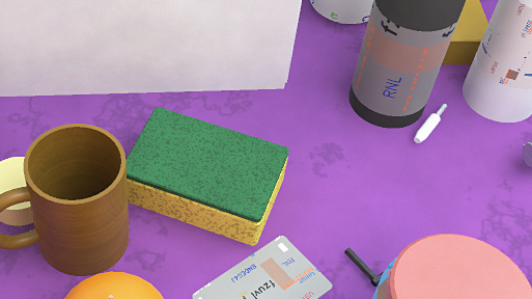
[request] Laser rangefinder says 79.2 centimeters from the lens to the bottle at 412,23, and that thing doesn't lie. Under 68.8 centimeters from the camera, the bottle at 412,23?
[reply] Nope
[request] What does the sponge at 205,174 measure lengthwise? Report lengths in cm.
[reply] 15.1 centimeters
